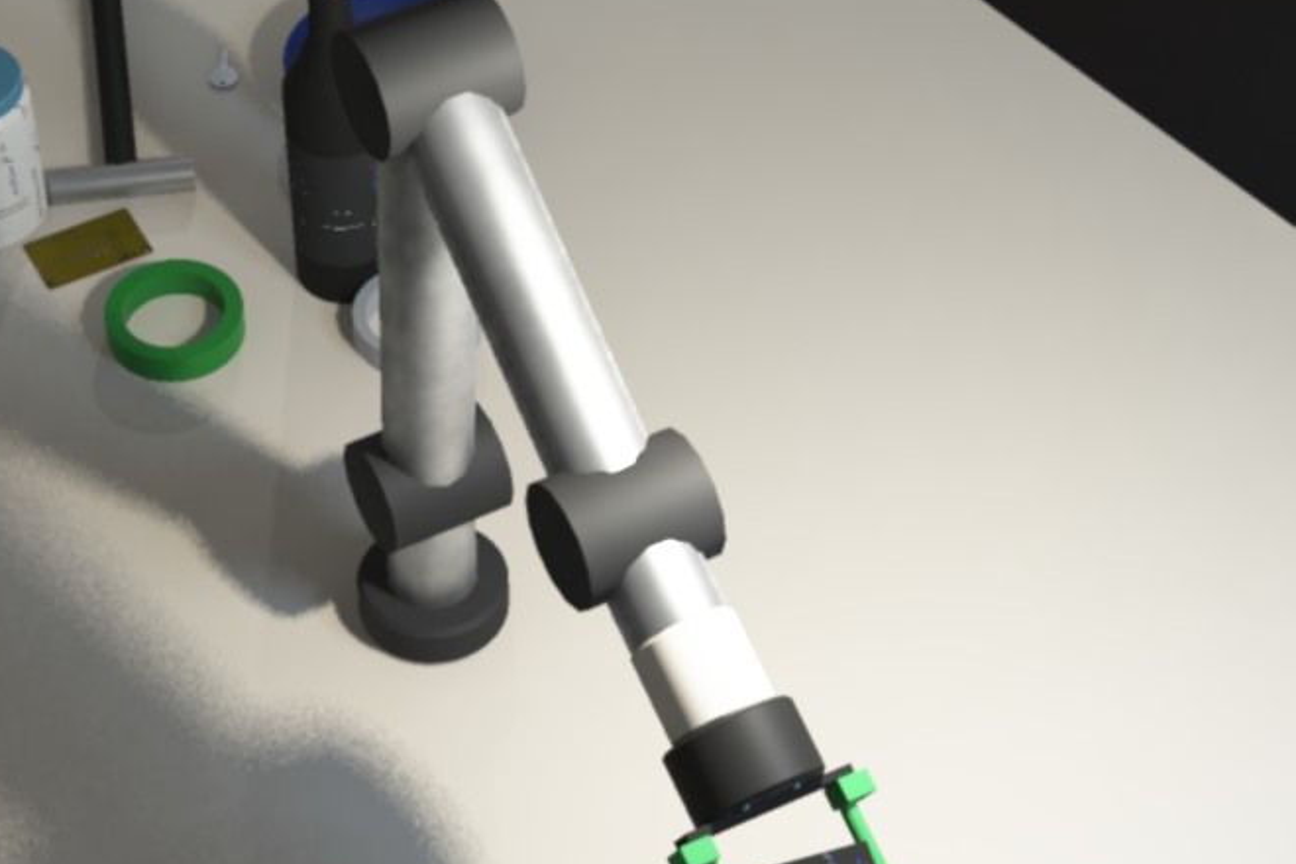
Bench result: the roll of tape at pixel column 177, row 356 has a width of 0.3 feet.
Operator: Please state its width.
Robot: 0.3 feet
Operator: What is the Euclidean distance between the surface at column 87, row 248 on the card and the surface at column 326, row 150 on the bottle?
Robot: About 0.7 feet
